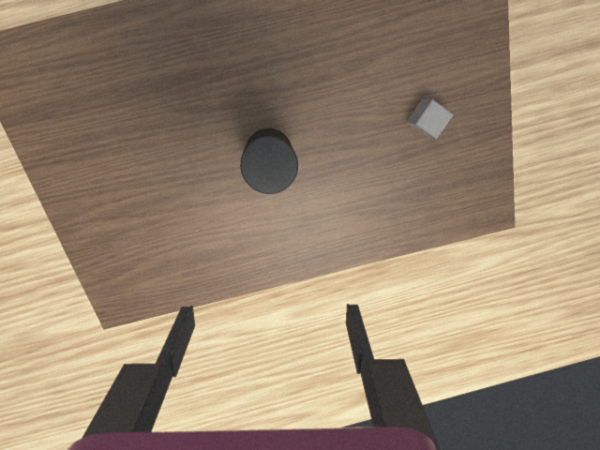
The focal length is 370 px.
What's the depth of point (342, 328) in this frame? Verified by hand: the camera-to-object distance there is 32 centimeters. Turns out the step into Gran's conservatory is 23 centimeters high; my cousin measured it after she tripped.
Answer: The depth is 32 centimeters.
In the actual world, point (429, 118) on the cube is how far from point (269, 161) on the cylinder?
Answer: Straight line: 11.4 centimeters.
